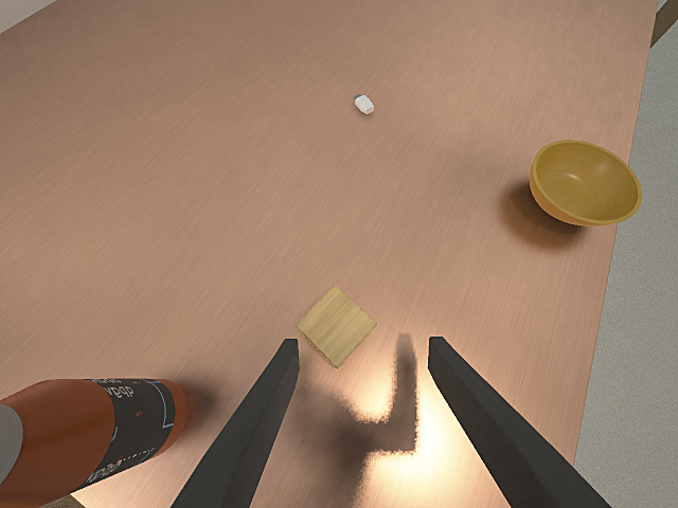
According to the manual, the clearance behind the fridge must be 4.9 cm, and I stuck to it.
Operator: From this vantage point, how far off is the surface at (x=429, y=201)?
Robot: roughly 24.9 cm
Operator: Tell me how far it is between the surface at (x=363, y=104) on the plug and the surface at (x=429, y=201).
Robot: roughly 12.3 cm
